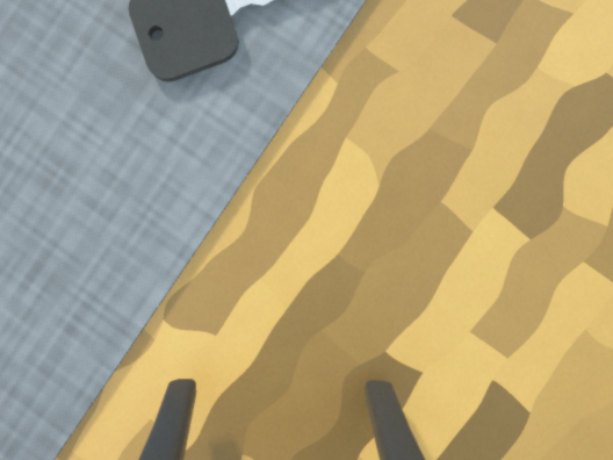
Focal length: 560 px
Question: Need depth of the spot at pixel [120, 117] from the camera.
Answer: 0.148 m.

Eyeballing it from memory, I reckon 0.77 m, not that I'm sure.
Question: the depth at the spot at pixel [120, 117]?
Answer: 0.148 m.

